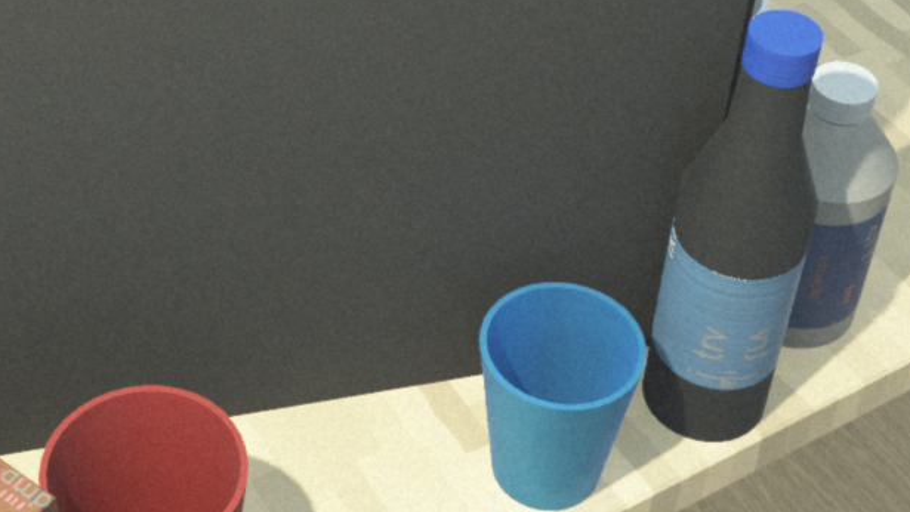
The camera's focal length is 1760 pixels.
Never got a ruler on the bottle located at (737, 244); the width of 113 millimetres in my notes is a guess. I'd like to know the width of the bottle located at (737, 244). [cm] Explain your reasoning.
Distance from the camera ≈ 76.9 cm
Edges: (674, 211), (809, 238)
Span in pixels = sqrt((809 - 674)^2 + (238 - 211)^2) = 138 px
Real span = distance from the camera * span in pixels / focal length = 76.9 * 138 / 1760 = 6.0 cm
